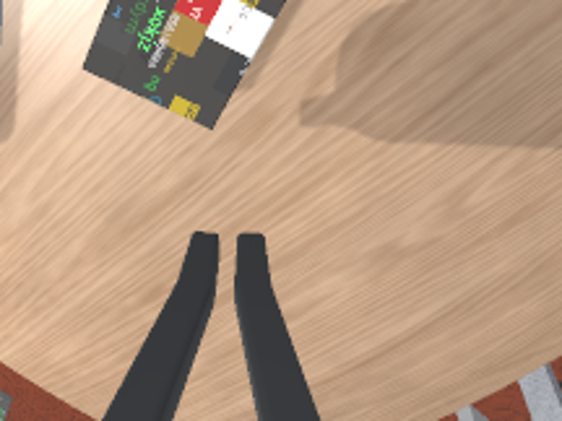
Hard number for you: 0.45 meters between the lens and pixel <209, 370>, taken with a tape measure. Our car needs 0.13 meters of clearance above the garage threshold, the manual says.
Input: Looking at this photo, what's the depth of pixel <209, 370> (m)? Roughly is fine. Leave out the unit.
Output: 0.45
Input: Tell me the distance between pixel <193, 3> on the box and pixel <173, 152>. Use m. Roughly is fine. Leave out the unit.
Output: 0.12
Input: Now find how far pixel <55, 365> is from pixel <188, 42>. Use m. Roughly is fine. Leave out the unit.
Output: 0.36
